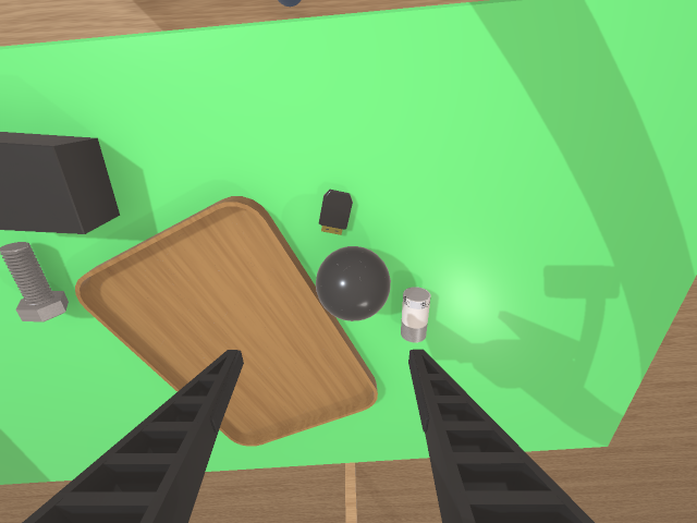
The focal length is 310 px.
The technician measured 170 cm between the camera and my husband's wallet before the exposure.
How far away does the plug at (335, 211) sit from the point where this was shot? Approx. 26.6 cm.
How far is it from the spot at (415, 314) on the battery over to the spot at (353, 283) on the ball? Approx. 8.9 cm.
